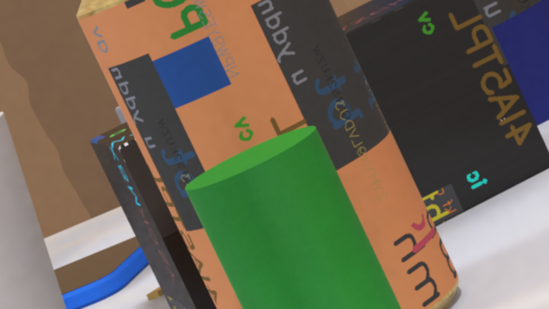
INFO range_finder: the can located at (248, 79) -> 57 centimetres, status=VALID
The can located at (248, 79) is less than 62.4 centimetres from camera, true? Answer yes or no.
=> yes
